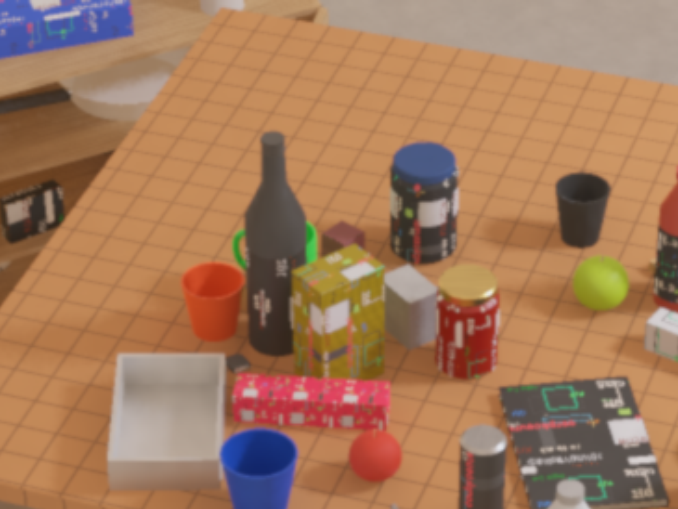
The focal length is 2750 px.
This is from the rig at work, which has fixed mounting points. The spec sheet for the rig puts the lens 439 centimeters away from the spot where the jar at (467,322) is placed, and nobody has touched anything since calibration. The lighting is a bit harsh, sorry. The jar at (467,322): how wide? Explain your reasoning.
Distance = 439.0 cm (from the question)
Edges: (437, 320), (499, 322)
Span in the image = √((499 − 437)² + (322 − 320)²) = 62 px
True span = distance × span in the image / focal length = 439.0 × 62 / 2750 = 9.9 cm
